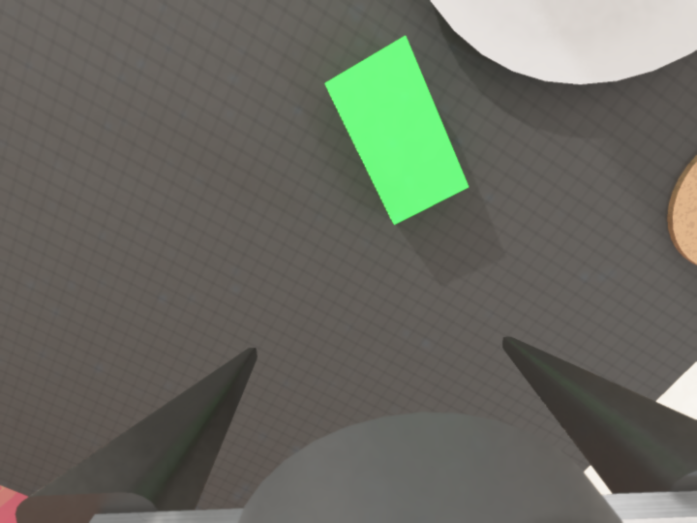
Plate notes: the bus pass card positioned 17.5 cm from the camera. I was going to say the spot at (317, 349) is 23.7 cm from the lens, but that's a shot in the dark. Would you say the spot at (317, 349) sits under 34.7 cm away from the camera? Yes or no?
yes
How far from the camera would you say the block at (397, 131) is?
The camera sees the block at (397, 131) at a depth of 18.6 cm.
